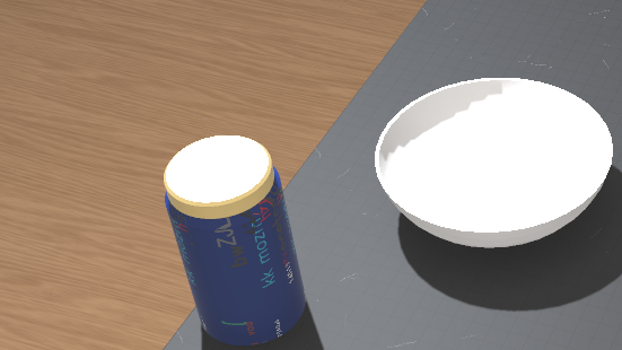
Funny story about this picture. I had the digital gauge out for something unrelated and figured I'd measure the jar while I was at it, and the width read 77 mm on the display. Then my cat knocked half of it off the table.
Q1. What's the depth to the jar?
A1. roughly 889 mm

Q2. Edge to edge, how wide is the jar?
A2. 77 mm

